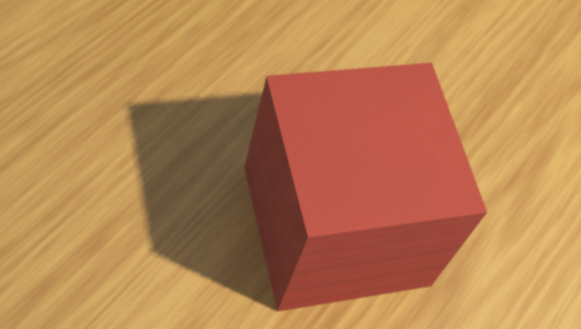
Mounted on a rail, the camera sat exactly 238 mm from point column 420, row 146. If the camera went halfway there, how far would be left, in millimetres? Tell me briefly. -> It works out to 119 mm.
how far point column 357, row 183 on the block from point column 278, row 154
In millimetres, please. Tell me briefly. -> I get 24 mm.
